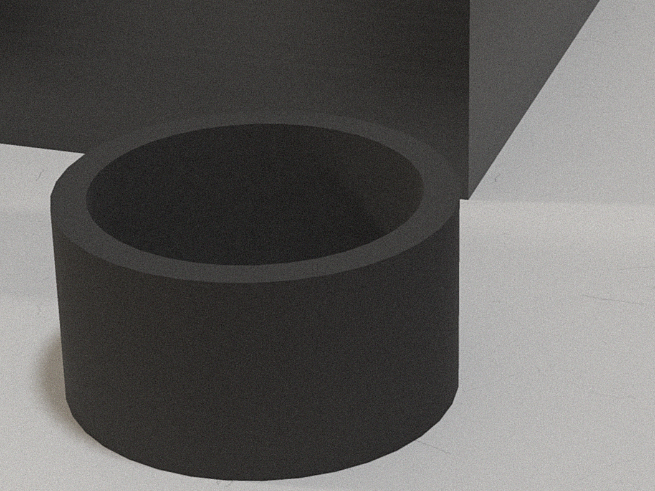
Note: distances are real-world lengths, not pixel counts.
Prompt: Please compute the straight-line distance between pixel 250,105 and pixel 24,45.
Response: 6.9 centimetres

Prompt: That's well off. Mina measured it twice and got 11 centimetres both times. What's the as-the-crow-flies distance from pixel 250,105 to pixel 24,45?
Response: 11 centimetres

